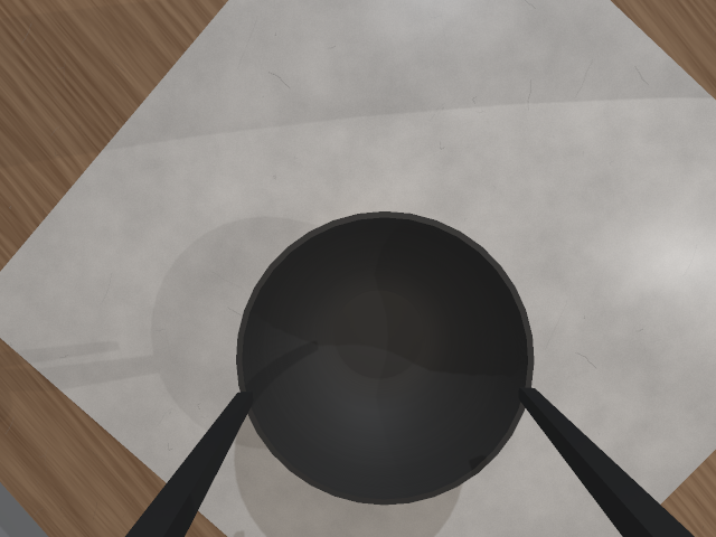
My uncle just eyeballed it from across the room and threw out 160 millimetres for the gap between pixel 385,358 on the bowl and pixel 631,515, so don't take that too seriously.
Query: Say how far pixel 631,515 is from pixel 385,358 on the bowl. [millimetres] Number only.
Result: 145
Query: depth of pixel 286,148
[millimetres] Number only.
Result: 215
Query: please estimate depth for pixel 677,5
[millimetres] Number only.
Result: 208
